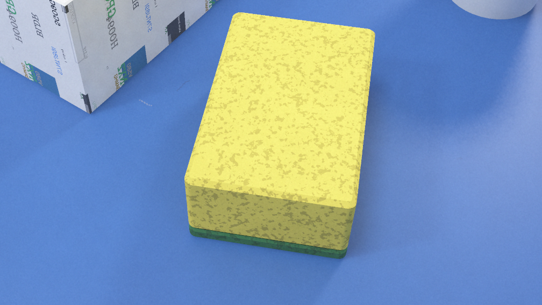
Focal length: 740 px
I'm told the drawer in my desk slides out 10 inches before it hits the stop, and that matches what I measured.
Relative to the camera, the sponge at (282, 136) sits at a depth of 12.1 inches.
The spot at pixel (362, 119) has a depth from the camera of 12.4 inches.
